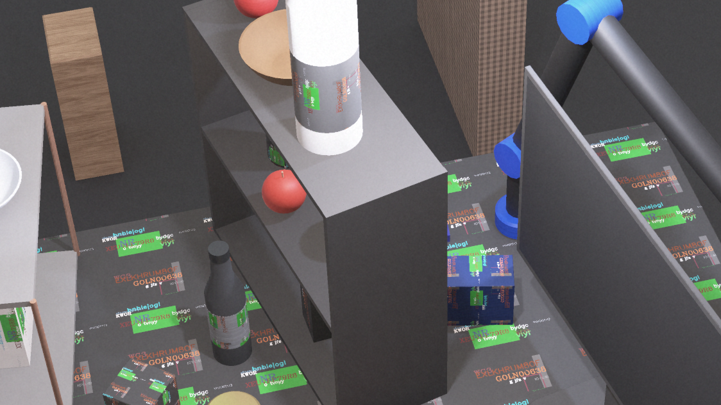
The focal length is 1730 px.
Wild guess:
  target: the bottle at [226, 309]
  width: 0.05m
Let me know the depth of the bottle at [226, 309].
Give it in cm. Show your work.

True size ≈ 5.8 cm
Edges: (206, 305), (245, 300)
Apparent size = √((245 - 206)² + (305 - 300)²) = 39 px
Distance = focal length × true size / apparent size = 1730 × 5.8 / 39 = 257.3 cm
